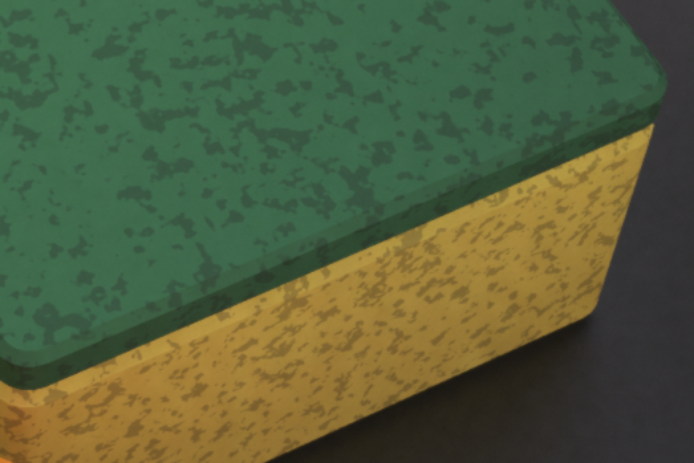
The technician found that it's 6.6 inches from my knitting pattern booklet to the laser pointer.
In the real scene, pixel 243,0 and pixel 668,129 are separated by 2.7 inches, point to point.
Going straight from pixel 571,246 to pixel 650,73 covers 0.9 inches.
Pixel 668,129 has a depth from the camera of 13.9 inches.
